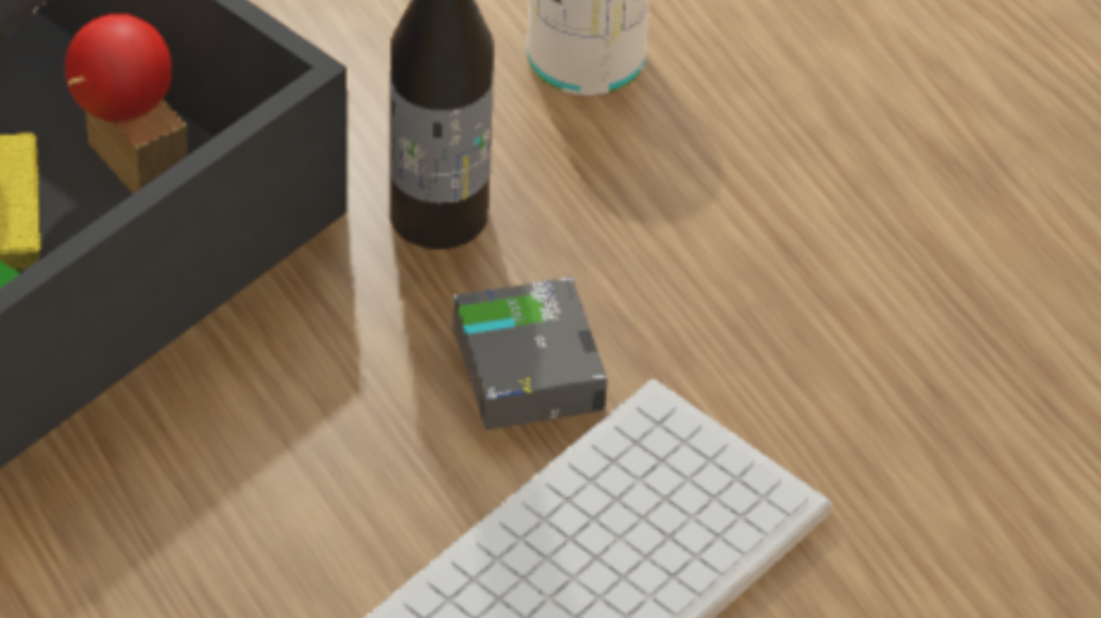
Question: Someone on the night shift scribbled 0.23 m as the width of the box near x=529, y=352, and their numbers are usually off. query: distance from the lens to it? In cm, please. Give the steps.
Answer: True size ≈ 7.4 cm
Opposite edges: (465, 363), (594, 342)
Apparent size = √((594 − 465)² + (363 − 342)²) = 131 px
Focal length ≈ 3700 px
Distance = focal length × true size / apparent size = 3700 × 7.4 / 131 = 209.0 cm
